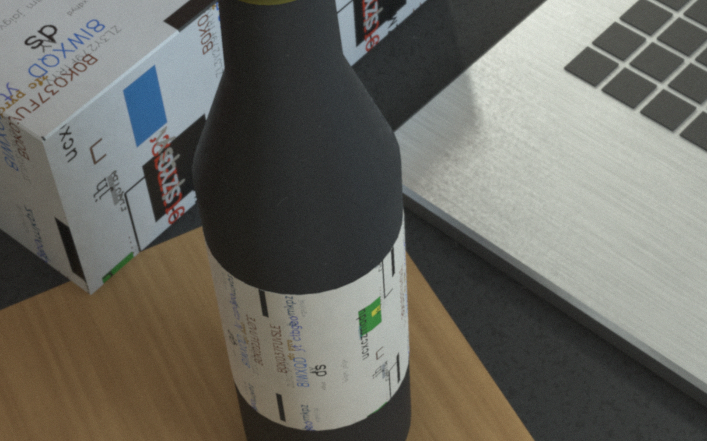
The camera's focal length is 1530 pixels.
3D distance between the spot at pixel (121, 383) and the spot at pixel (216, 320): 1.7 inches
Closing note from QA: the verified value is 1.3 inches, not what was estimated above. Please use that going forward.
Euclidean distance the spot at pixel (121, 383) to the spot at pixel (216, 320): 1.3 inches
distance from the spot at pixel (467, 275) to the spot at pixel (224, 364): 3 inches
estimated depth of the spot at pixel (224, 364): 16.9 inches
